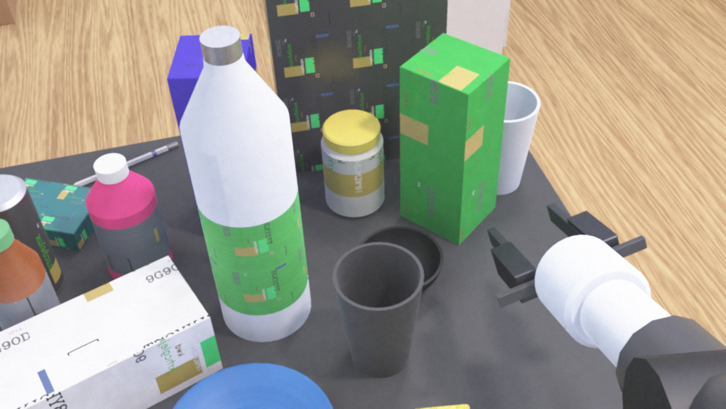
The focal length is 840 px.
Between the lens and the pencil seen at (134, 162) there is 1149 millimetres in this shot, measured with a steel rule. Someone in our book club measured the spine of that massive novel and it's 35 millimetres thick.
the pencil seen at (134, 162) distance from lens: 1149 millimetres
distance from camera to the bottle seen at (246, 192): 774 millimetres
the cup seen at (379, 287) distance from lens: 887 millimetres
